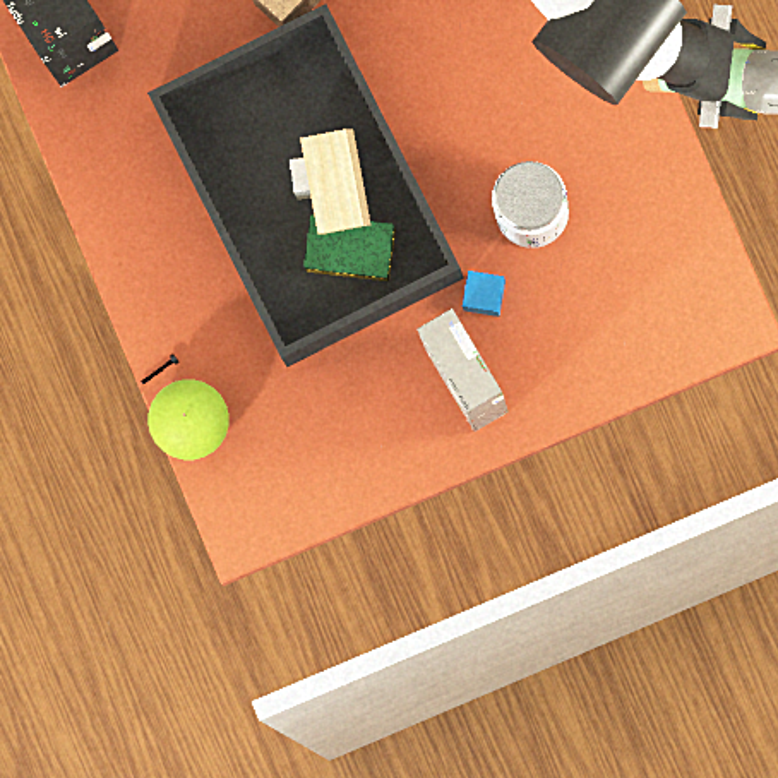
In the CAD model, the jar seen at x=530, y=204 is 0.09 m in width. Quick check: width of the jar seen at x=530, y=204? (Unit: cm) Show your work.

Actual size = 9.0 cm (your figure)
No estimate is needed, so the answer is 9.0 cm.
